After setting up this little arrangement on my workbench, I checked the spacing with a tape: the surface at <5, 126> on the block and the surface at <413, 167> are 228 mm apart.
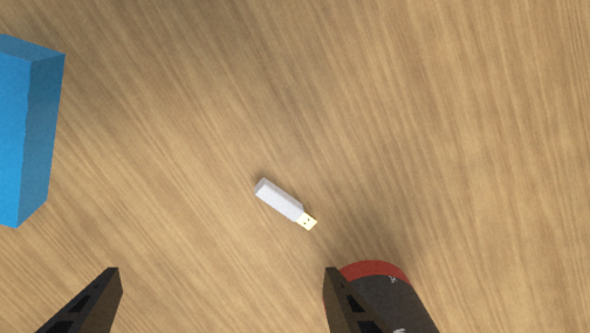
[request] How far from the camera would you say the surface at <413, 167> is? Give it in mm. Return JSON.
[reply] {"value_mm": 229}
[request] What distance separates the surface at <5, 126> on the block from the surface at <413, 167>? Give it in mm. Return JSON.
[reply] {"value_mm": 228}
